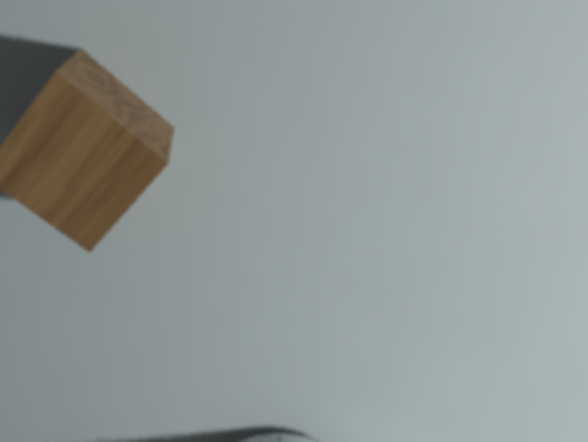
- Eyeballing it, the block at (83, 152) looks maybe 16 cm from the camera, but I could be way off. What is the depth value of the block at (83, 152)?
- 12.5 cm
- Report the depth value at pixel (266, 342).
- 18.7 cm
